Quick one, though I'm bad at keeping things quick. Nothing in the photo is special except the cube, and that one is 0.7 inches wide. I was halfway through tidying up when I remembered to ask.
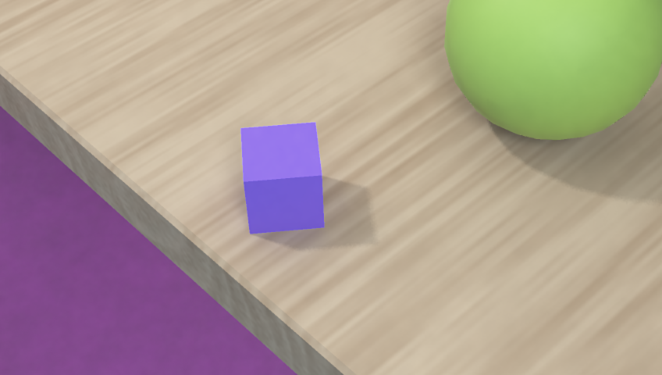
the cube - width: 0.7 inches
